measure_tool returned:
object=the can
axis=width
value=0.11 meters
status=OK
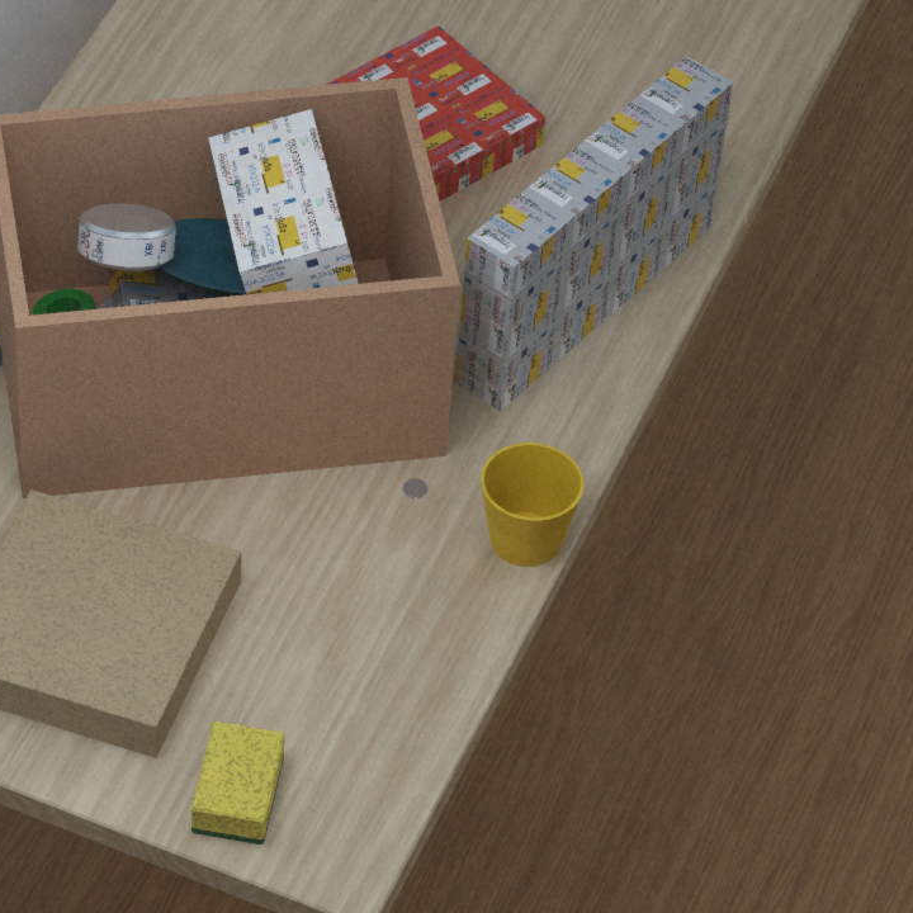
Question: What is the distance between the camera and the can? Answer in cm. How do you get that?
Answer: Actual size ≈ 11.0 cm (from the question)
Edges: (79, 233), (174, 240)
Apparent size = √((174 − 79)² + (240 − 233)²) = 95 px
Focal length ≈ 3820 px
Distance from the camera = focal length × actual size ÷ apparent size = 3820 × 11.0 ÷ 95 = 442.3 cm
